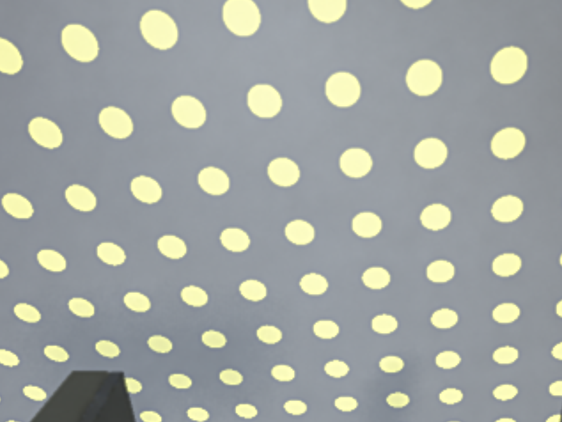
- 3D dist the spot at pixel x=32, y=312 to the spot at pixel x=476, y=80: 16.1 centimeters.
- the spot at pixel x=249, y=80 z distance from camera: 14 centimeters.
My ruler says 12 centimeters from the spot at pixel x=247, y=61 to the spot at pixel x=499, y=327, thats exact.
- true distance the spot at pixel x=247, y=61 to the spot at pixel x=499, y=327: 12 centimeters.
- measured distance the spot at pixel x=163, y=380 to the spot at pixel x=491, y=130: 15.7 centimeters.
